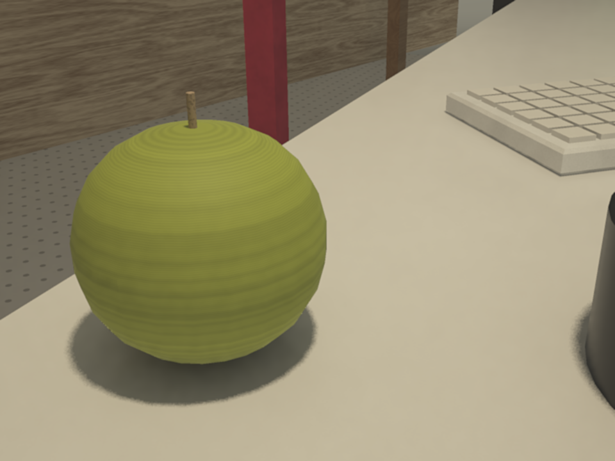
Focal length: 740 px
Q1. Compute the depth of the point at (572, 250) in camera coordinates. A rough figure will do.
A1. Approx. 30 cm.

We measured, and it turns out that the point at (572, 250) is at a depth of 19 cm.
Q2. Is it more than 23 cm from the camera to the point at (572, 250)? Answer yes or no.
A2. No.

